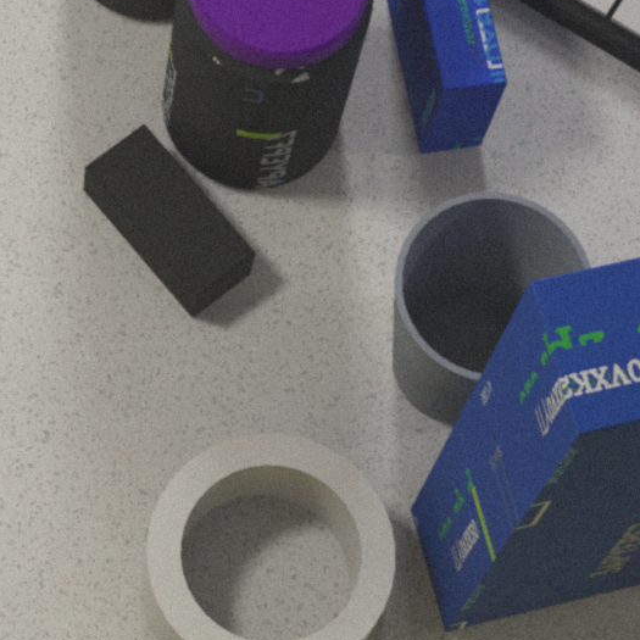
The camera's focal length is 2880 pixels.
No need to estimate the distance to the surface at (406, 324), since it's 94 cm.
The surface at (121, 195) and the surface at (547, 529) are 22 cm apart.
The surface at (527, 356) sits 80 cm from the camera.
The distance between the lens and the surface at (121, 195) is 101 cm.
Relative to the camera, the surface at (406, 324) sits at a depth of 94 cm.
